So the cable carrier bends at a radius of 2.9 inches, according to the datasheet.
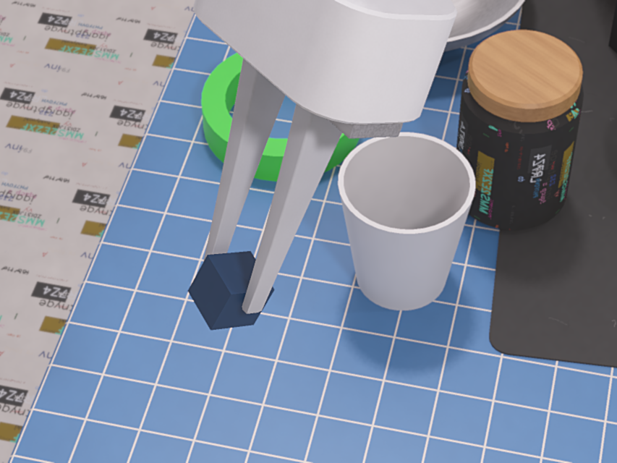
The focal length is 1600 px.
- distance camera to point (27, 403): 75.5 inches
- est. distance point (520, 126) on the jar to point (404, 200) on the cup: 3.5 inches
